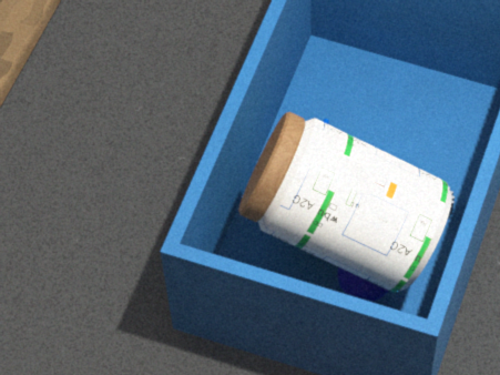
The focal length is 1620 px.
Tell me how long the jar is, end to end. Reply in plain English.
My estimate is 137 mm.

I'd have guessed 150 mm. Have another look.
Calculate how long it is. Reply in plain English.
About 137 mm.

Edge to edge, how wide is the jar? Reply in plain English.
It measures about 86 mm.

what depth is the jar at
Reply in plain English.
The jar sits about 1108 mm away.

